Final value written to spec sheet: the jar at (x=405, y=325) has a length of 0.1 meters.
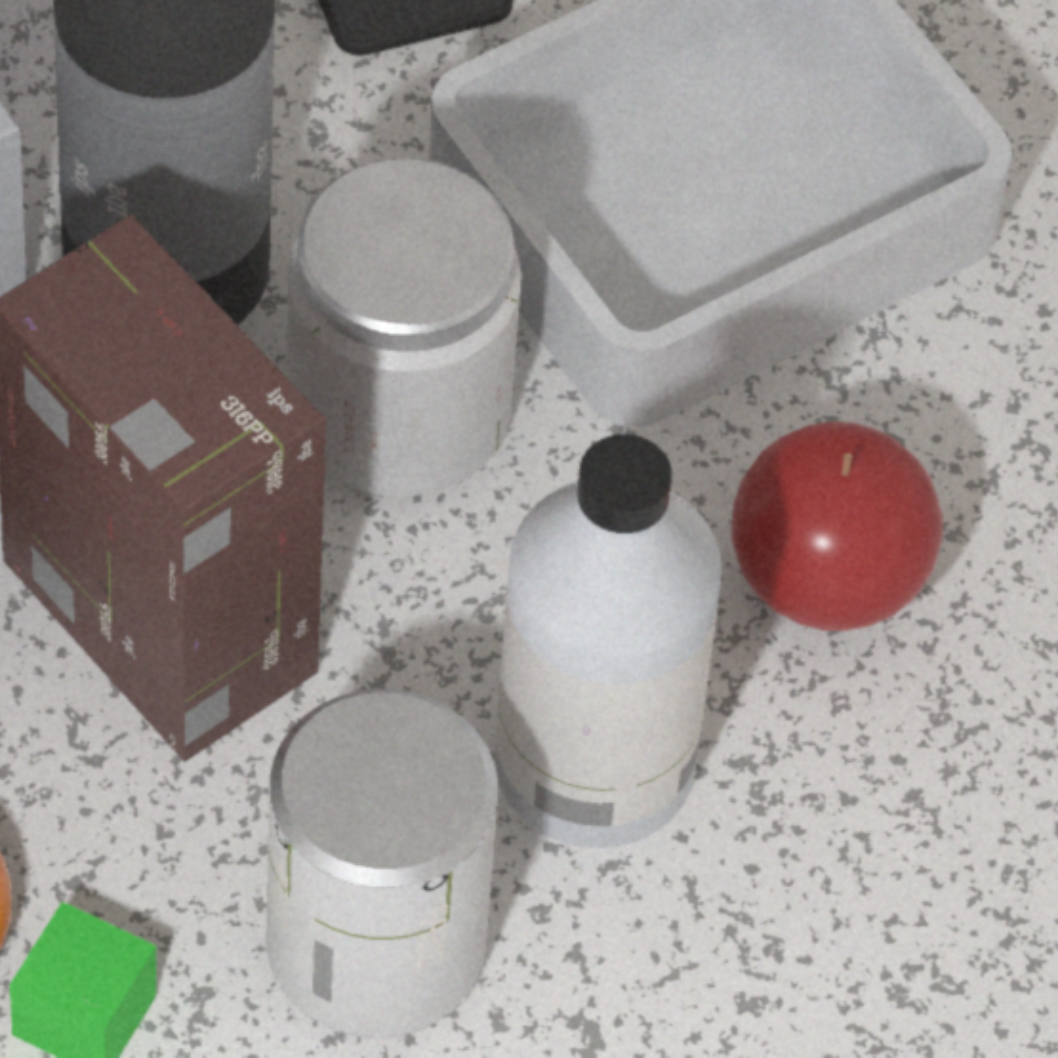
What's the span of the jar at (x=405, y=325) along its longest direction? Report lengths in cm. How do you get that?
True size = 10.0 cm, as given
Answer: 10.0 cm
